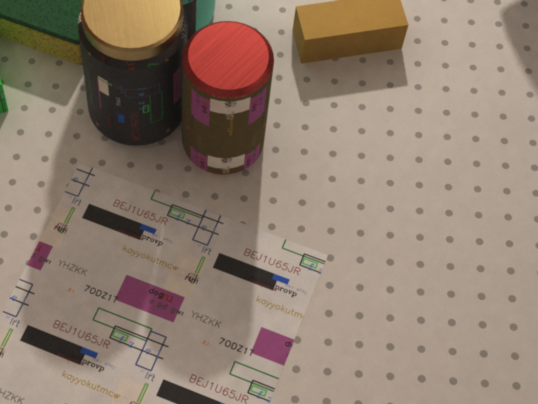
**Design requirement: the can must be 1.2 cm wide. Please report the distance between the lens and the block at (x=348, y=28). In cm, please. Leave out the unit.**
99.2

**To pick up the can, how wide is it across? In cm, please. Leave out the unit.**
6.4

